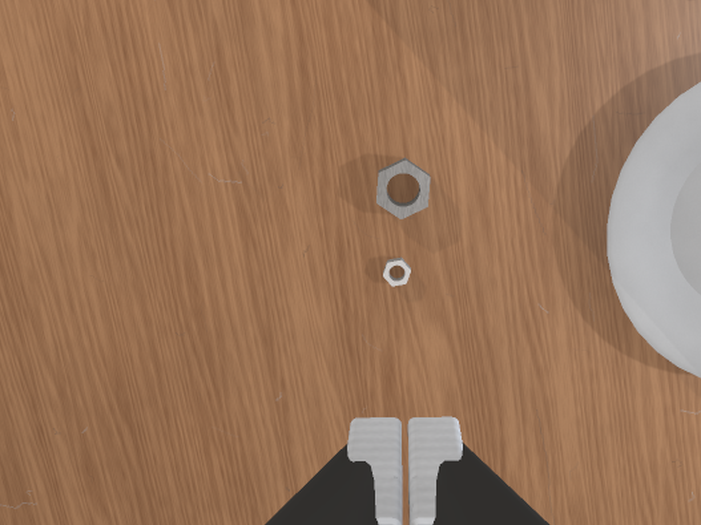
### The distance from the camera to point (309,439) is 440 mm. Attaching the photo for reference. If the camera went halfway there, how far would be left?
220 mm.

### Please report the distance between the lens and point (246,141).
406 mm.

